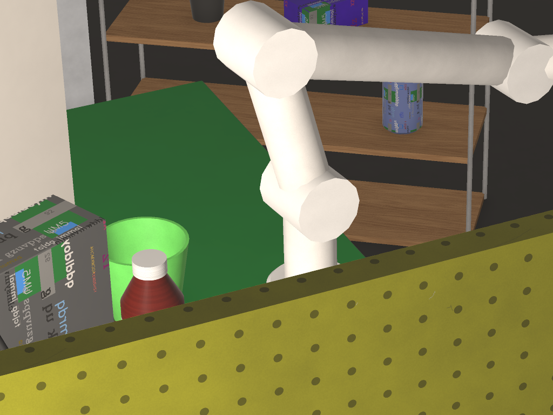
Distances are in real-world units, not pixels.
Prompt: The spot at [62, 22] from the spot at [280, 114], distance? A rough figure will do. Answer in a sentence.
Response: The distance from the spot at [62, 22] to the spot at [280, 114] is 94 inches.

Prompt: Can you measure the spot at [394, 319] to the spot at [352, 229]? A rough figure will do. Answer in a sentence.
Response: A straight line from the spot at [394, 319] to the spot at [352, 229] would be 105 inches long.

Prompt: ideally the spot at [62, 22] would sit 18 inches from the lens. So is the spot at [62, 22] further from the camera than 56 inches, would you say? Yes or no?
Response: Yes

